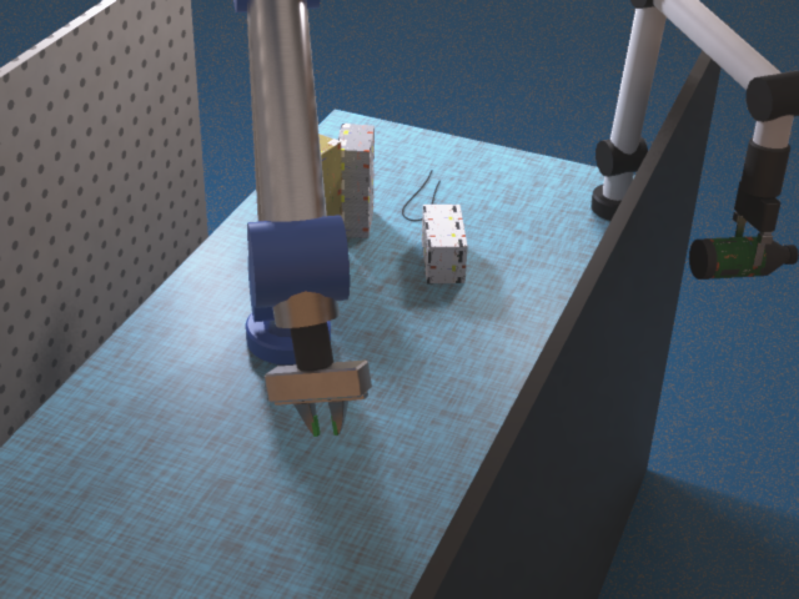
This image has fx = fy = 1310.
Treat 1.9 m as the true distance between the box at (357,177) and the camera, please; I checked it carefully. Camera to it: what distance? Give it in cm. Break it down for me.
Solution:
Depth ≈ 190.0 cm (your figure)
No estimate is needed, so the answer is 190.0 cm.
